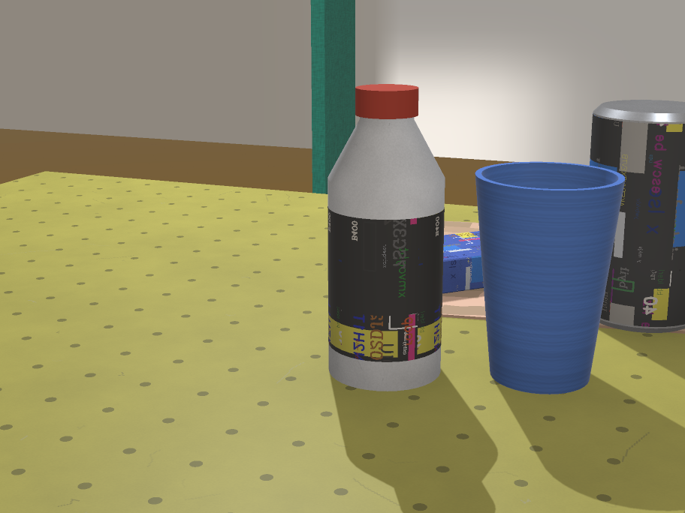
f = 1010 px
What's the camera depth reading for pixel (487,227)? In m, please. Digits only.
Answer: 0.474
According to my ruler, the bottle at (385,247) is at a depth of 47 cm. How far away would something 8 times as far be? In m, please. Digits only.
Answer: 3.76
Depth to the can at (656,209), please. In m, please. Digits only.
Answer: 0.54
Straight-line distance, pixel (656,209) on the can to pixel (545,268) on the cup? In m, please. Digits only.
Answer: 0.112
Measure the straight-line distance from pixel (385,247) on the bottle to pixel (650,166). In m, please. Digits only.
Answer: 0.163
